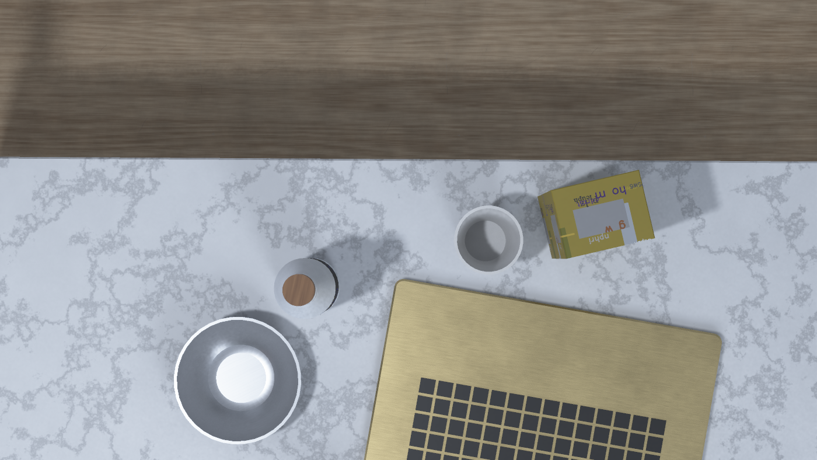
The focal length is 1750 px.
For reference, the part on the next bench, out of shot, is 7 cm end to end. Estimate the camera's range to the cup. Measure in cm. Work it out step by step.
True span ~ 7.0 cm
Edges: (454, 239), (522, 239)
Apparent span = 522 - 454 = 68 px
Distance = focal length * true span / apparent span = 1750 * 7.0 / 68 = 180.1 cm
